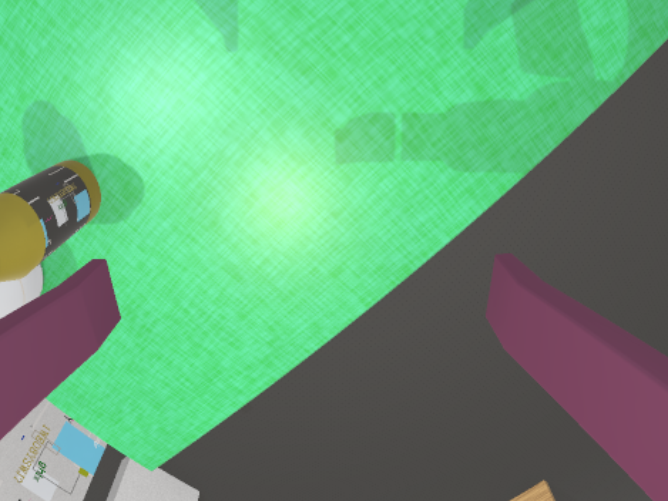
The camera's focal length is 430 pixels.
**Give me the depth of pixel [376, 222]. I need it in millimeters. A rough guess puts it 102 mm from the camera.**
269

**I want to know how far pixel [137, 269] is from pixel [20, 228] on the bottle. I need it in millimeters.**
109

